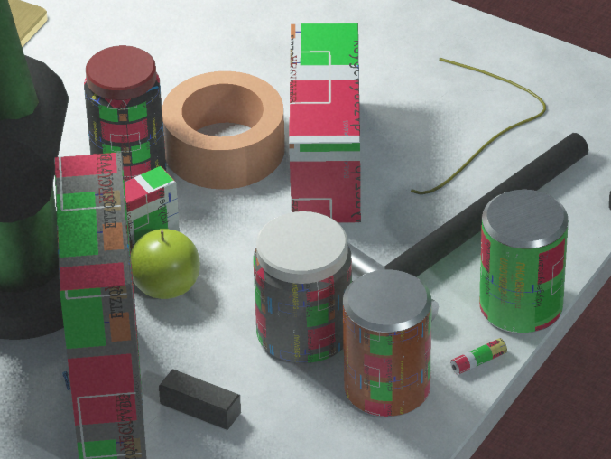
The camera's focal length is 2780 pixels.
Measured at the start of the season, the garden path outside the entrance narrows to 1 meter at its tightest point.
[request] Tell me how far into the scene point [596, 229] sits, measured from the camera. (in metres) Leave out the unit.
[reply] 2.52
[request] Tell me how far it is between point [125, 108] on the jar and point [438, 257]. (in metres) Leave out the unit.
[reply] 0.31
